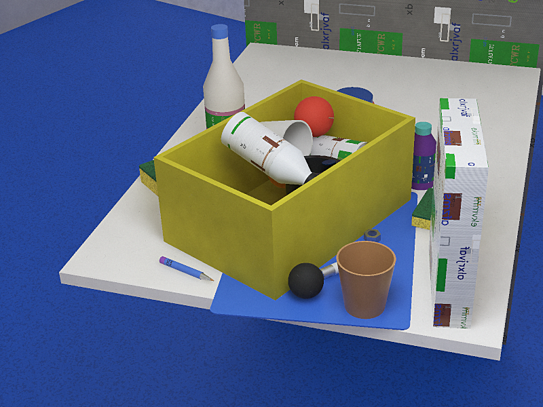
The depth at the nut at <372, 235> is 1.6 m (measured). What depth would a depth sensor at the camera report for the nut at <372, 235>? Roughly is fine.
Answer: The camera is 1.6 m from the nut at <372, 235>.
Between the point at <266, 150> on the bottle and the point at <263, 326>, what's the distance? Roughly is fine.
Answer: I get 1.4 m.
